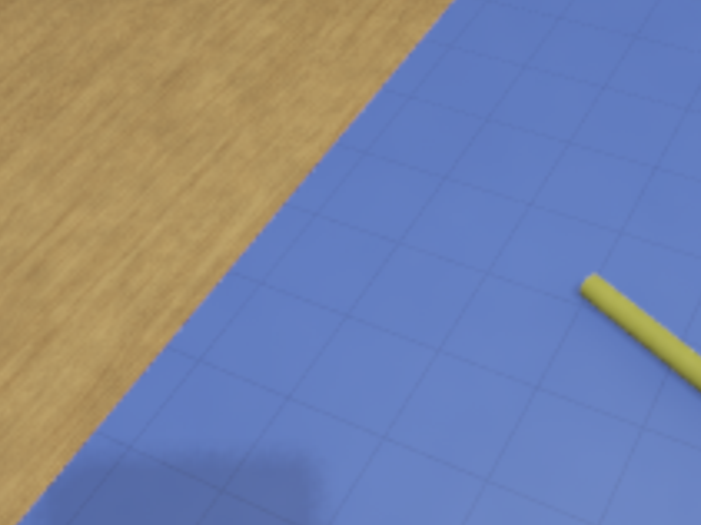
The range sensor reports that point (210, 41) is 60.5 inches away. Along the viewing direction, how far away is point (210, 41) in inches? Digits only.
60.5

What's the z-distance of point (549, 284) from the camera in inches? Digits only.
6.8

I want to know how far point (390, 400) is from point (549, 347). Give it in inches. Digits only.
1.3

